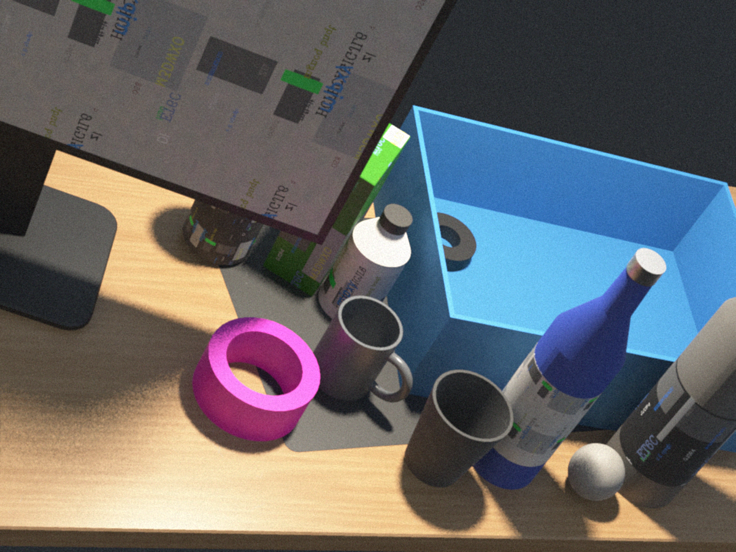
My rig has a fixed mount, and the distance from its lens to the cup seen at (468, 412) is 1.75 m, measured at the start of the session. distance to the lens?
1.75 m
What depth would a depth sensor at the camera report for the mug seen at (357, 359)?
1.72 m
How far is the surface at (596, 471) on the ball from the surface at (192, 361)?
0.45 m
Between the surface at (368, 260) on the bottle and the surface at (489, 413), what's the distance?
0.21 m
